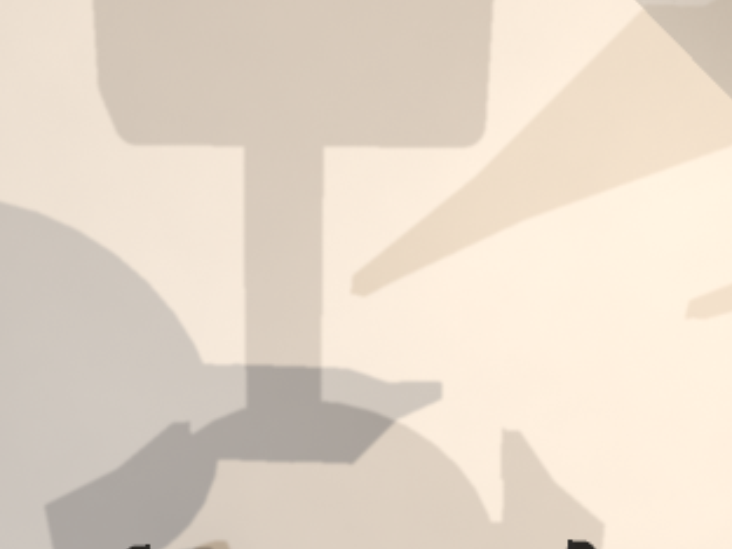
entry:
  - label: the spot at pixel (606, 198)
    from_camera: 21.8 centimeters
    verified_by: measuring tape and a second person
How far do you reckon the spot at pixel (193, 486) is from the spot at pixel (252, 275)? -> 7.9 centimeters
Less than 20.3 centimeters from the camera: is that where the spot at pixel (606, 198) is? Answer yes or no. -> no
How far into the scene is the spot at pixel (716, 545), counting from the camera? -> 23.8 centimeters
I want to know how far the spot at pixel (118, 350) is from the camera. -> 24.3 centimeters
